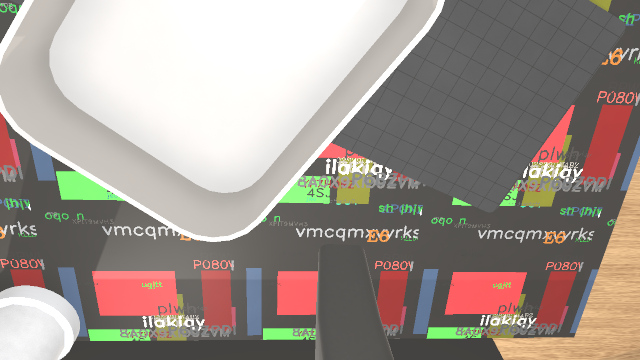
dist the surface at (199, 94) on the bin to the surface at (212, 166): 67mm
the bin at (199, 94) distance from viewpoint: 406mm
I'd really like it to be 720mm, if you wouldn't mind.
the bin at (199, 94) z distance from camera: 406mm
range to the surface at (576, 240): 500mm
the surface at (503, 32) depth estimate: 403mm
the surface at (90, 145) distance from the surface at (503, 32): 346mm
